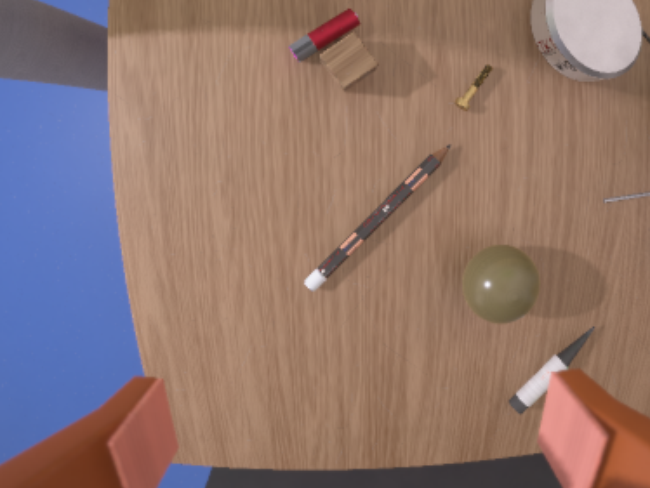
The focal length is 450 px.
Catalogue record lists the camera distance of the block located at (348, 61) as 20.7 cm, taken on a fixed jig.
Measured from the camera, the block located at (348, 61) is 20.7 cm away.
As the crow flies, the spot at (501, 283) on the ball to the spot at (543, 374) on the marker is 9.4 cm.
